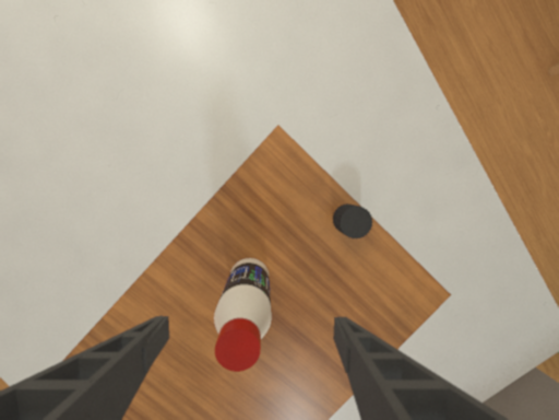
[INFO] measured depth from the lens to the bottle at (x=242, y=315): 16.8 cm.
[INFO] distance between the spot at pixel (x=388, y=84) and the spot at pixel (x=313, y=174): 12.8 cm.
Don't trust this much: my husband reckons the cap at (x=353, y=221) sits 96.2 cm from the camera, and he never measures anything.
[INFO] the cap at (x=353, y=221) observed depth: 24.4 cm.
